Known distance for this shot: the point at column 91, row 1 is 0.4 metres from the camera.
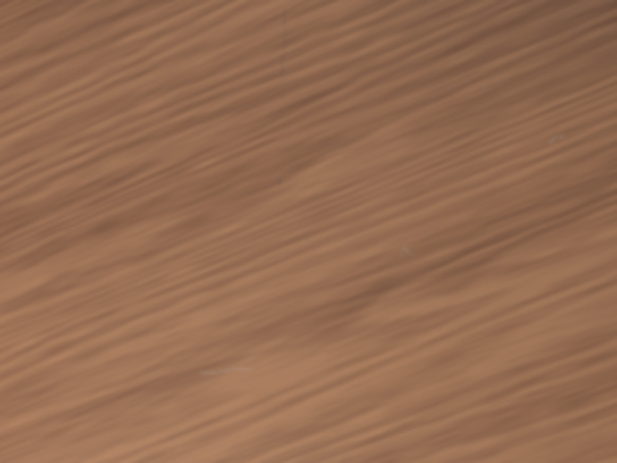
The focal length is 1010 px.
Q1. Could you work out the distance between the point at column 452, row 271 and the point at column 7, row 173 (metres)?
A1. 0.17 metres

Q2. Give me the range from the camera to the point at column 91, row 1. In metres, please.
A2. 0.4 metres

